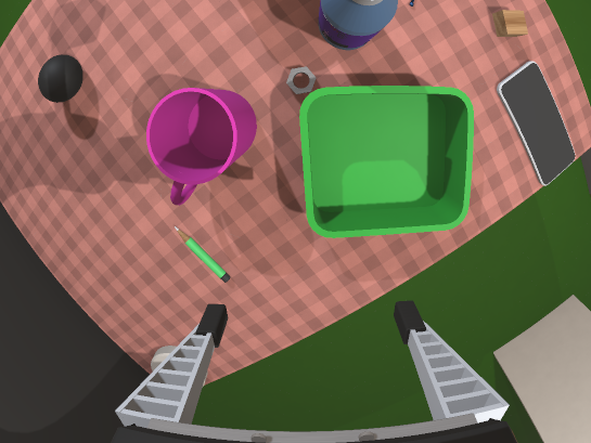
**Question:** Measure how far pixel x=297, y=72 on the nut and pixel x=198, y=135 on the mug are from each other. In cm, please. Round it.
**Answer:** 12 centimetres.

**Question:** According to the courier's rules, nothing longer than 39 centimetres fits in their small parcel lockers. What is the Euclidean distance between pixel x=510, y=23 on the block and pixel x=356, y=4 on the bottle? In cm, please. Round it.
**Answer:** 21 centimetres.

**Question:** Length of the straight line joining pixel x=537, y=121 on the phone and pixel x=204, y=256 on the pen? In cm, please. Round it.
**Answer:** 43 centimetres.

